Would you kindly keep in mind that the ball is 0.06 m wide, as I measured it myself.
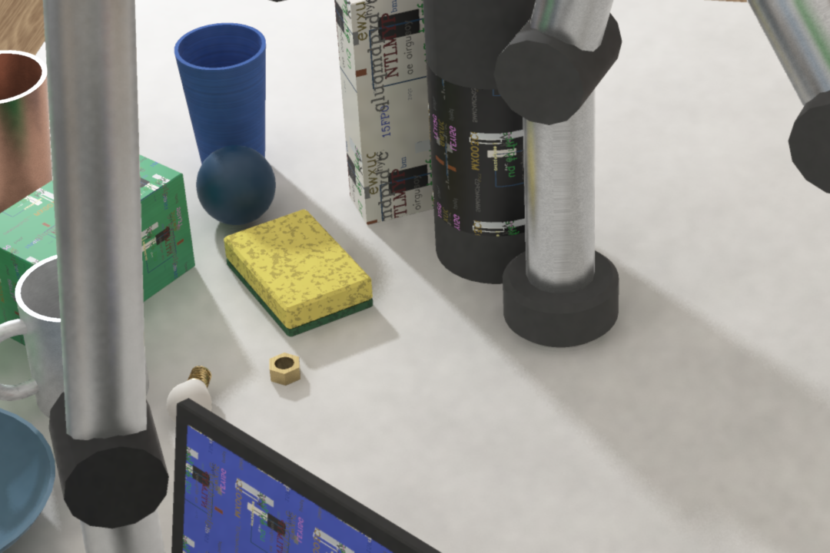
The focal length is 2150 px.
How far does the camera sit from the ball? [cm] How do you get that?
True span: about 6.0 cm, as given
Edge pixels: (196, 185), (275, 185)
Apparent span = 275 - 196 = 79 px
Distance = focal length * true span / apparent span = 2150 * 6.0 / 79 = 163.3 cm
